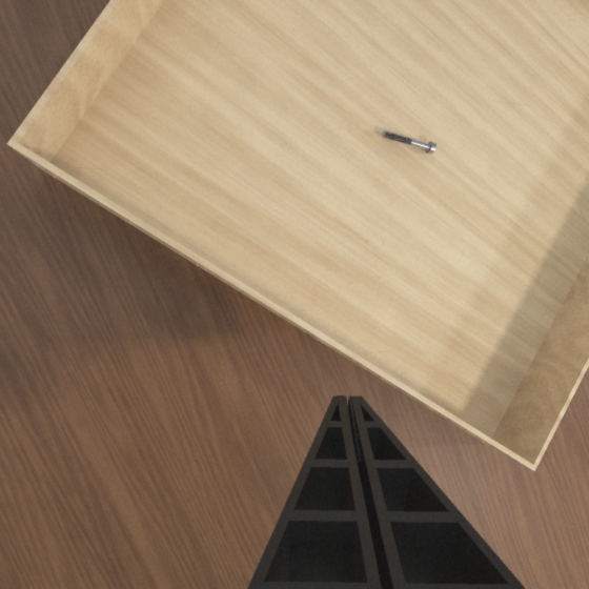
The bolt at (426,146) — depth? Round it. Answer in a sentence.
I'd estimate 19 centimetres.

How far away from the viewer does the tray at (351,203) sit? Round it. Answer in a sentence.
It's about 19 centimetres away.

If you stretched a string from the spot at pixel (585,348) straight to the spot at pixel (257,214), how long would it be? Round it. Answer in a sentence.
That's roughly 17 centimetres.

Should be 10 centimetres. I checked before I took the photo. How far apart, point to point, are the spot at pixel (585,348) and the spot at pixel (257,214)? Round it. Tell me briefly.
10 centimetres

